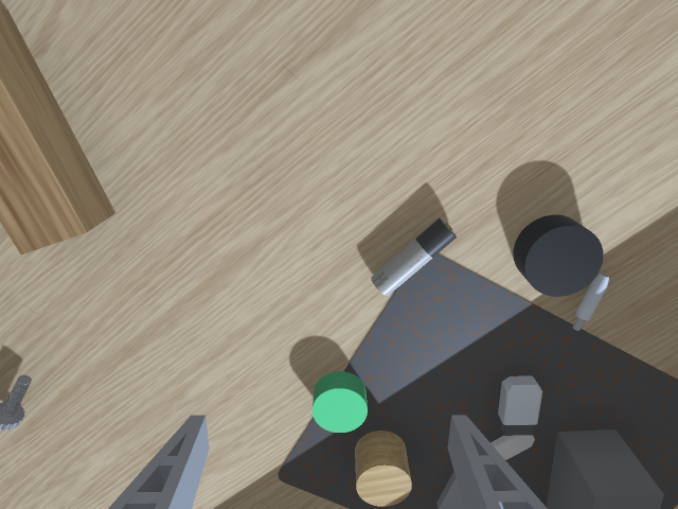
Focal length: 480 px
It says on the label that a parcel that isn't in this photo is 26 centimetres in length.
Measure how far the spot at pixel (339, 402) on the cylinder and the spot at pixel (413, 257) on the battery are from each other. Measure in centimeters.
It's about 13 centimetres.
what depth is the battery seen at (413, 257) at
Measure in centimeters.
33 centimetres from the camera.
